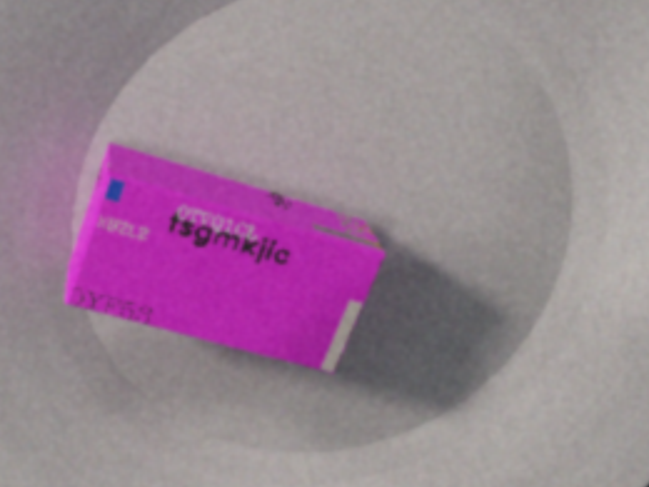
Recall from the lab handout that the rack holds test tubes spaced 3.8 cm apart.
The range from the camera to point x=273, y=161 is 21.8 cm.
